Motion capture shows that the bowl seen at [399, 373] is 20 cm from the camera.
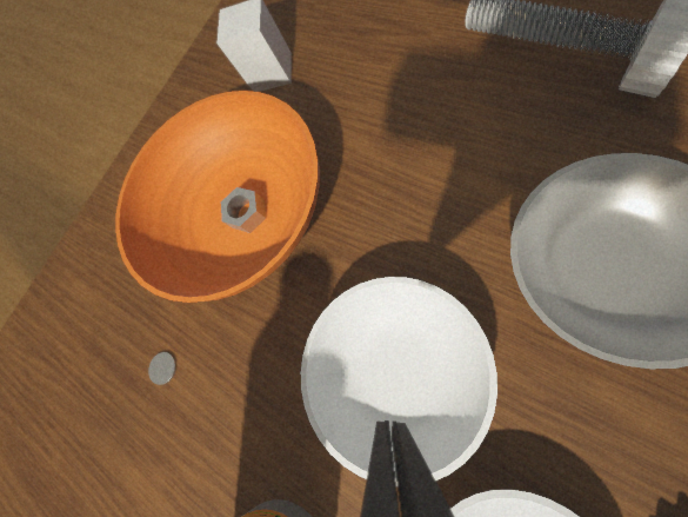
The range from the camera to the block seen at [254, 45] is 25 cm.
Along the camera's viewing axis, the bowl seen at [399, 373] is 20 cm out.
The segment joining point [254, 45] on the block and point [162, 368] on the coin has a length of 23 cm.
